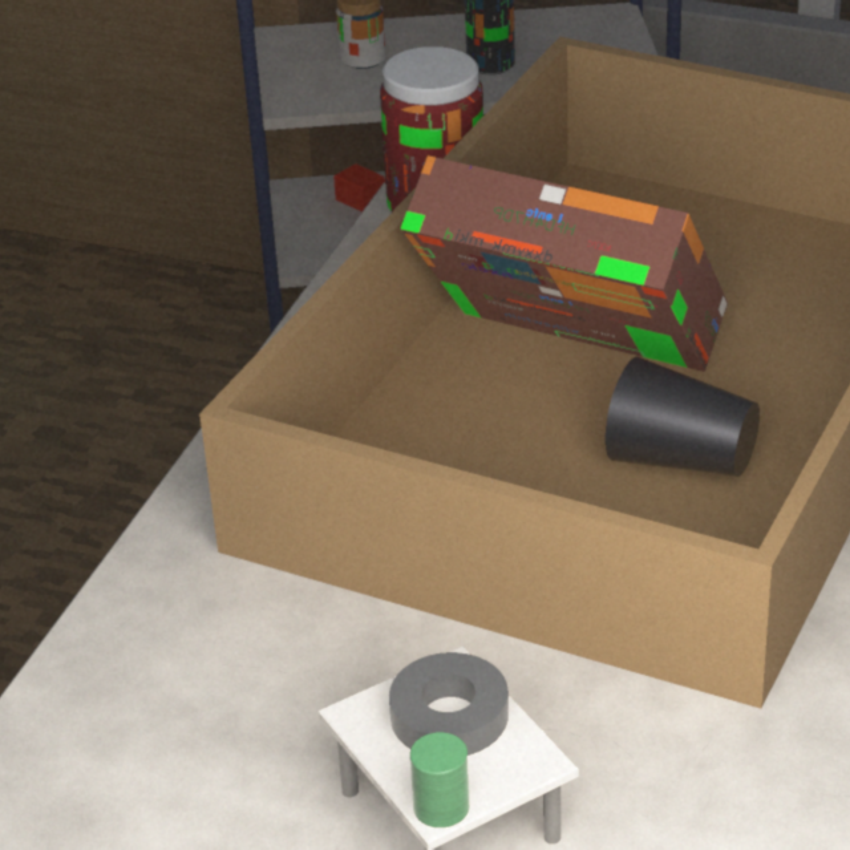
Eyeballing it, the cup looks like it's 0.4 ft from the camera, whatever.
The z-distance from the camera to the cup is 5 ft.
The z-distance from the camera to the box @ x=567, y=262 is 5.1 ft.
